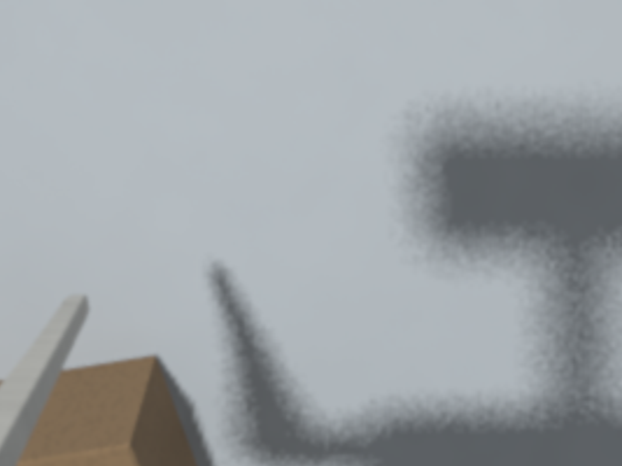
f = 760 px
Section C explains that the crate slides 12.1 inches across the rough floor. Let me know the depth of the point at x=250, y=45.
The point at x=250, y=45 sits about 6.9 inches away.
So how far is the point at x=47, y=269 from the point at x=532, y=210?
Roughly 5 inches.
